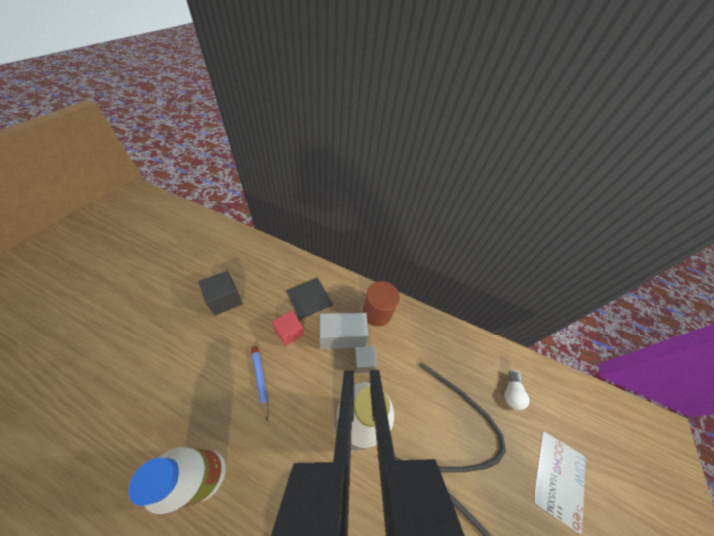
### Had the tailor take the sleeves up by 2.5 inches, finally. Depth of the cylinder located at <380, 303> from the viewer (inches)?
approx. 15.2 inches

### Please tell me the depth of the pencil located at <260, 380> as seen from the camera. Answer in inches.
approx. 13.9 inches

